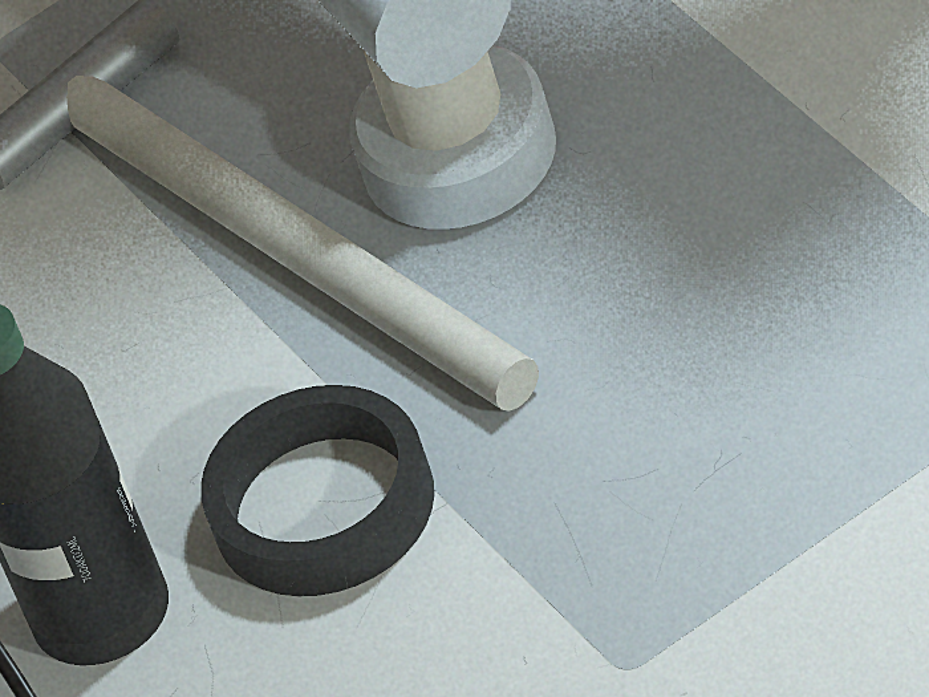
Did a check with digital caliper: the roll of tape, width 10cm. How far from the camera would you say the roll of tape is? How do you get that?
Real size ≈ 10.0 cm (from the question)
Edges: (211, 530), (423, 451)
Size in the image = √((423 − 211)² + (530 − 451)²) = 226 px
Focal length ≈ 5560 px
Depth = focal length × real size / size in the image = 5560 × 10.0 / 226 = 246.0 cm
